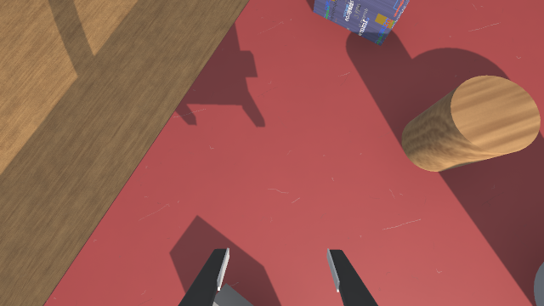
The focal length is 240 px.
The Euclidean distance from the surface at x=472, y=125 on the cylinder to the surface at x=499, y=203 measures 9.1 centimetres.
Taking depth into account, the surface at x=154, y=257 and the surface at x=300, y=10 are 25.2 centimetres apart.
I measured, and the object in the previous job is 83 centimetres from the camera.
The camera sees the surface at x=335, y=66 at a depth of 21.4 centimetres.
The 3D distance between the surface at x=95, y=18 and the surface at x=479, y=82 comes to 137.8 centimetres.
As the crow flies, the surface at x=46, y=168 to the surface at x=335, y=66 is 112.4 centimetres.
